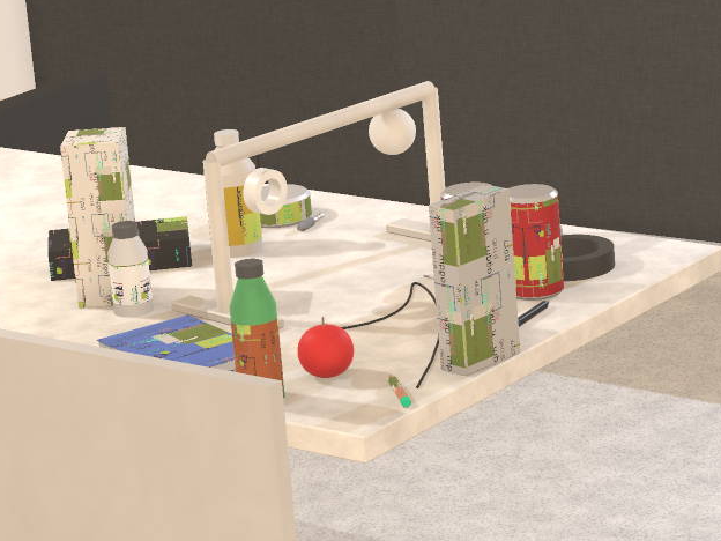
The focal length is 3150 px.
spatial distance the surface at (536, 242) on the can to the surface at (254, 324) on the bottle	1.4 feet
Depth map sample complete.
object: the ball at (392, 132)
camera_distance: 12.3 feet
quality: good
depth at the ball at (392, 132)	12.3 feet
